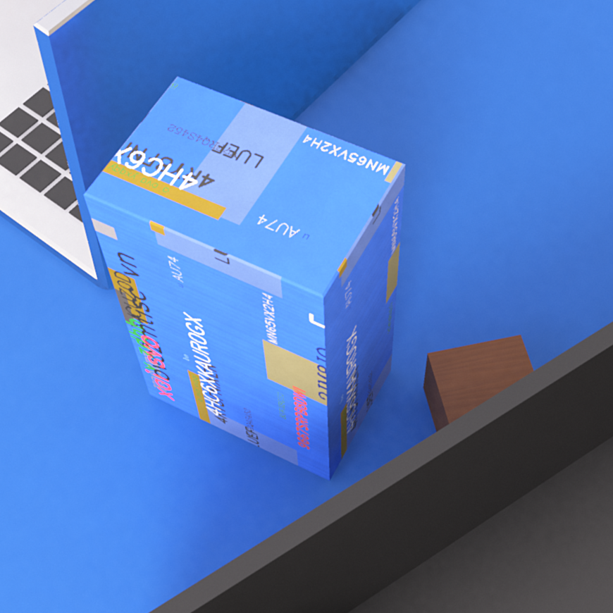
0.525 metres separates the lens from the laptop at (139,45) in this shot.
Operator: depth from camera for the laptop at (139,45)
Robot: 0.525 metres.
